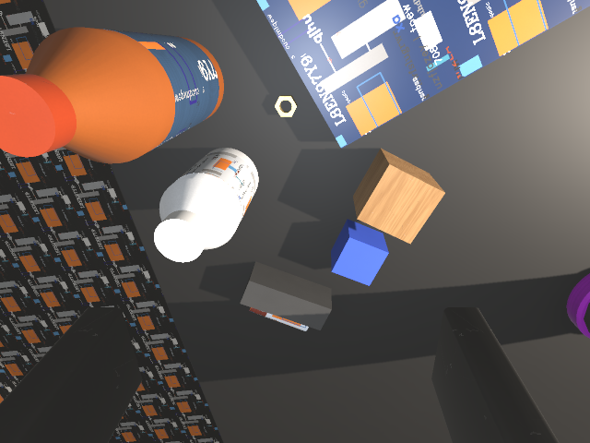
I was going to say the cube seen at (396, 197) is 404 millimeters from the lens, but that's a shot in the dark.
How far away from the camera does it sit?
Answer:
I'd say 281 millimeters.
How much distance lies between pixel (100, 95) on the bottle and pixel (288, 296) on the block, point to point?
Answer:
Approximately 236 millimeters.
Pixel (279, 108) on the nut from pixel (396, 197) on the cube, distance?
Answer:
Looks like 120 millimeters.
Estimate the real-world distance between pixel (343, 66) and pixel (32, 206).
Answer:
Roughly 1570 millimeters in a straight line.
